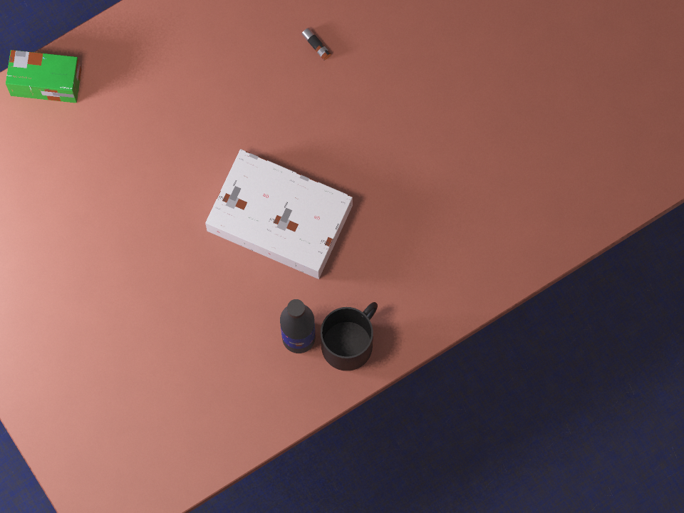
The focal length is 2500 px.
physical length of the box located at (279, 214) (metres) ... 0.23
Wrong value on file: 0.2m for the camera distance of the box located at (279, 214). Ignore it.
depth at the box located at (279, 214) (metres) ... 4.46
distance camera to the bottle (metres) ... 4.3
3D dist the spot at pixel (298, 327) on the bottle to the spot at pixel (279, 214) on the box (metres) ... 0.26
